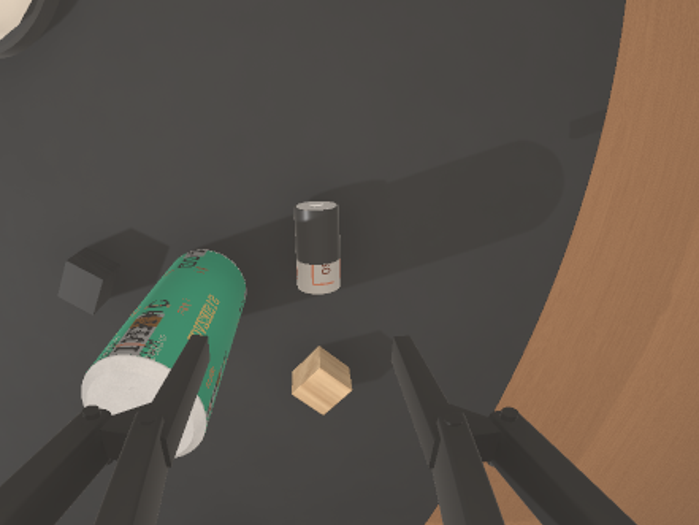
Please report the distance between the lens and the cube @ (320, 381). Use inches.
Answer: ~10.7 in
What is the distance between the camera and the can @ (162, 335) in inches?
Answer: ~6.3 in
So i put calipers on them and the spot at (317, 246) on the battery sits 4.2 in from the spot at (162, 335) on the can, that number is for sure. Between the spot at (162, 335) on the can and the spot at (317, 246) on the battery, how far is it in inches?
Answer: 4.2 in
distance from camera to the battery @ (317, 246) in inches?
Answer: ~9.6 in
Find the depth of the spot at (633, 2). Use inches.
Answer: ~35.5 in
